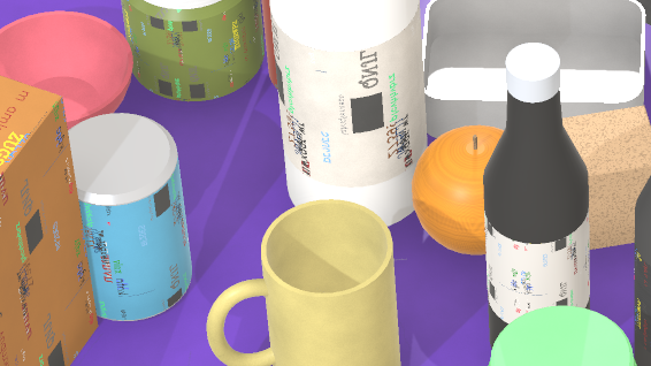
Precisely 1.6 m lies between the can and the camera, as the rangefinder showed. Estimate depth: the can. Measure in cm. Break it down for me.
Depth = 160.0 cm (as stated)
Answer: 160.0 cm
